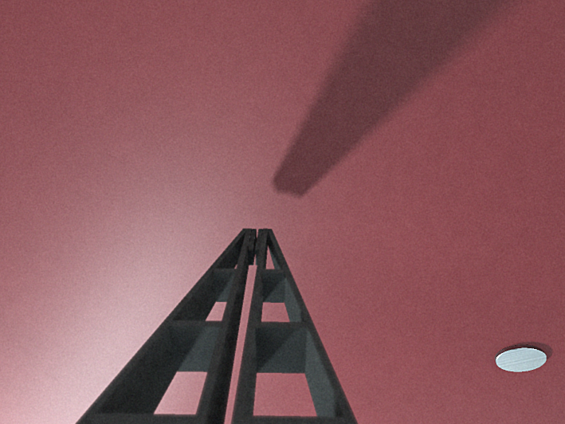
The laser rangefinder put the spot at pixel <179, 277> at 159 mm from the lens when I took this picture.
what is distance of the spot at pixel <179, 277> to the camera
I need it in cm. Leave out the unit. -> 15.9
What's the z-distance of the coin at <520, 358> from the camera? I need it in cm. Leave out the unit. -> 15.7
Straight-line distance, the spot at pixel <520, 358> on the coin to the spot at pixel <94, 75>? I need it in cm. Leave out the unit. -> 21.1
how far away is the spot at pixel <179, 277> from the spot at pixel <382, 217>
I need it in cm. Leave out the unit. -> 9.8
